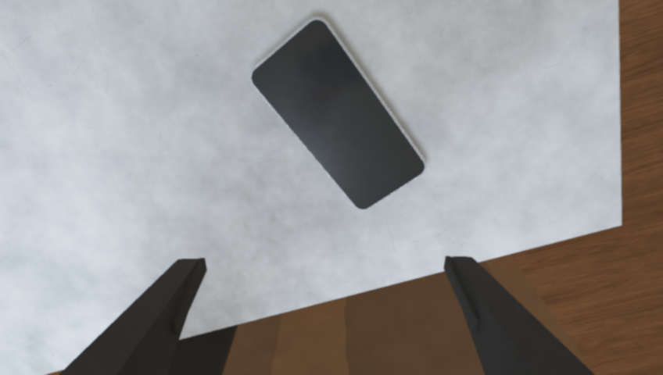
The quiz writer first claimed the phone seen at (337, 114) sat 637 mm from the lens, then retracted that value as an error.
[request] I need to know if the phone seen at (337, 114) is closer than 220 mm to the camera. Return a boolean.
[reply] False
